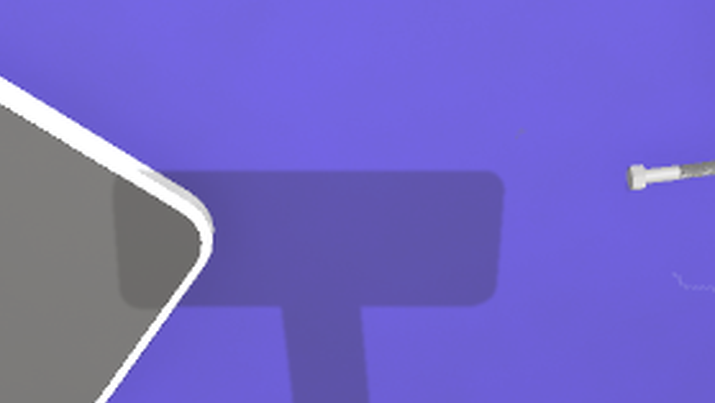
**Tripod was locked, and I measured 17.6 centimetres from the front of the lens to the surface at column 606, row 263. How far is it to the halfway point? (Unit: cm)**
8.8 centimetres

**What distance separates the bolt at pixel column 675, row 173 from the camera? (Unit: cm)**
~16.7 centimetres

